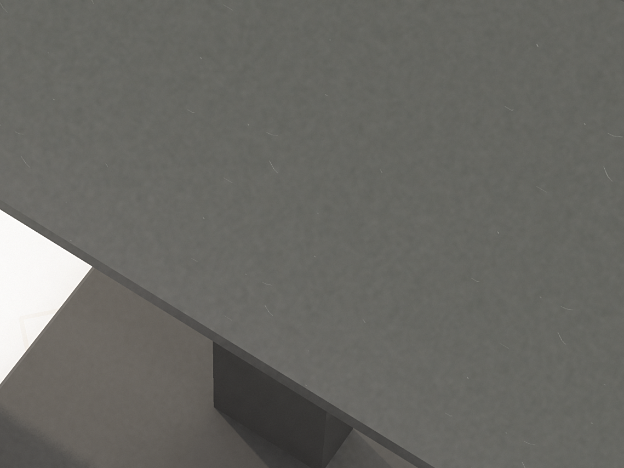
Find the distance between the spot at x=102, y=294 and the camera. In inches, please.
44 in
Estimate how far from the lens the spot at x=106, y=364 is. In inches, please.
43 in
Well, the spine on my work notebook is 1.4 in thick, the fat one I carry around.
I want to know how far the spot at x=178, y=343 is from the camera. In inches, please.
43 in
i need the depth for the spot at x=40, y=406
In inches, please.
43 in
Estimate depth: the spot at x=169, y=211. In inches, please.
36 in
